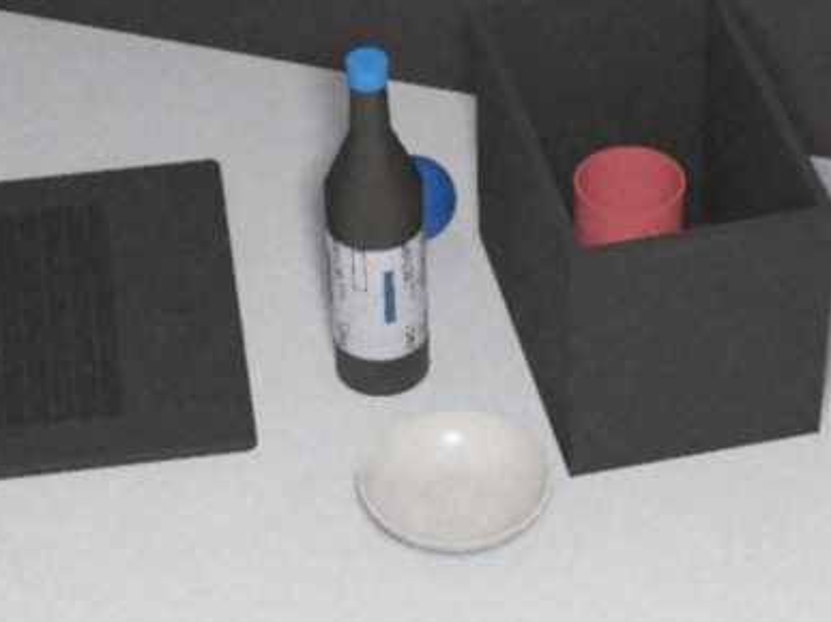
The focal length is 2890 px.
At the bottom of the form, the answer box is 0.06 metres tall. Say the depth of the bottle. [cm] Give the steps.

Real span ≈ 7.3 cm
Edges: (327, 225), (423, 219)
Span in the image = sqrt((423 - 327)^2 + (225 - 219)^2) = 96 px
Depth = focal length * real span / span in the image = 2890 * 7.3 / 96 = 219.8 cm
